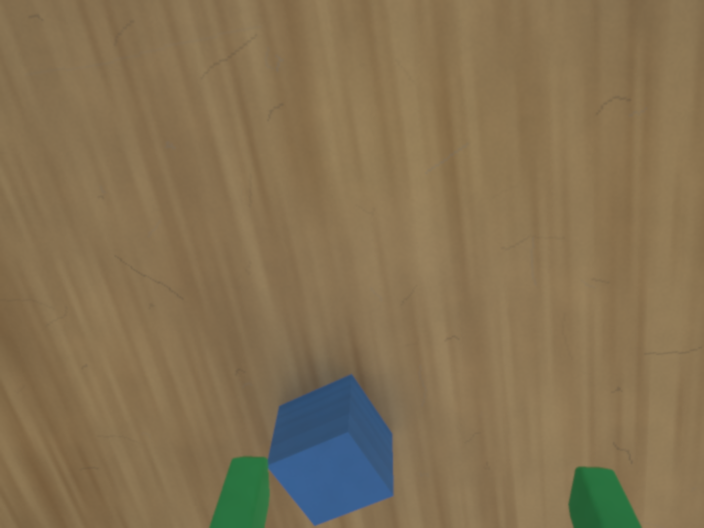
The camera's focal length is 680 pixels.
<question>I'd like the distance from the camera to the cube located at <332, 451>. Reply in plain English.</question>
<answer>17.9 cm, roughly.</answer>
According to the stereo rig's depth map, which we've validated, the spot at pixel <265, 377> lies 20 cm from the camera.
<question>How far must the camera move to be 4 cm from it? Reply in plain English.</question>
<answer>That would be 16 cm.</answer>
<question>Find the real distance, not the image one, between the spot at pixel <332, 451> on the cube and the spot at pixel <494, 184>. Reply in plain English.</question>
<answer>I get 8.1 cm.</answer>
